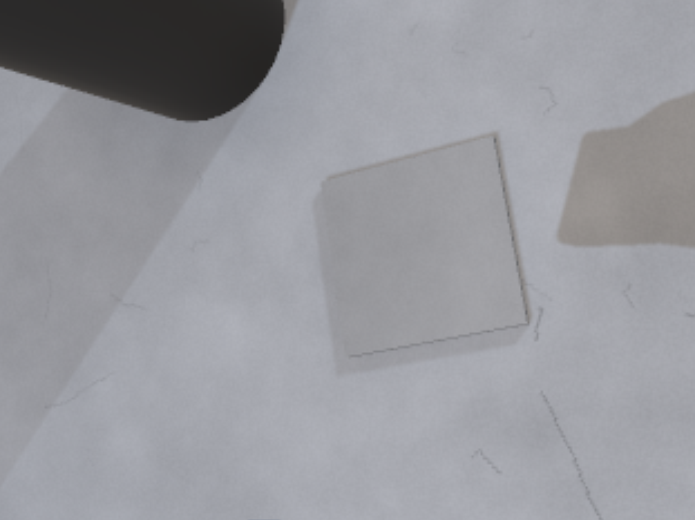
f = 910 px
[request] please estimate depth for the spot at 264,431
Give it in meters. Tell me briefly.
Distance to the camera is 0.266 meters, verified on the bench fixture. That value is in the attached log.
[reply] That's given as 0.266 meters.
